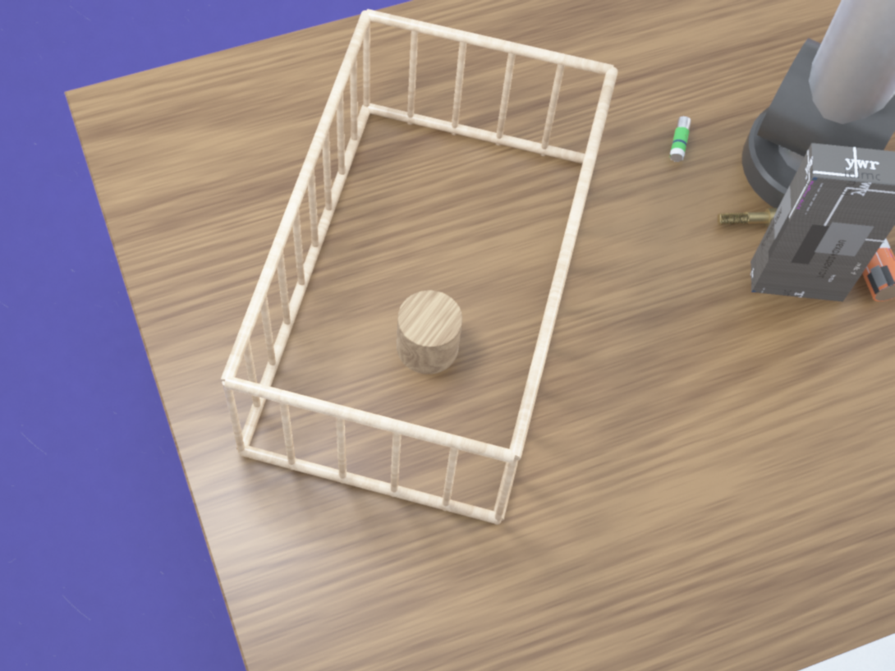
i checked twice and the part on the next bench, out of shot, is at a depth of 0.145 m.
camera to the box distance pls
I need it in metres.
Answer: Maybe 1.114 meters.
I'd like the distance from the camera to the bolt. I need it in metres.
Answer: Its depth is about 1.252 meters.
